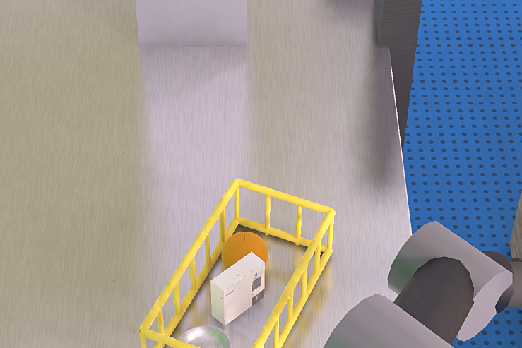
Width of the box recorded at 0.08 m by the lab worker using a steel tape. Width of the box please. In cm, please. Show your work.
Physical size = 8.0 cm (from the question)
There's nothing to calculate: the width is 8.0 cm.
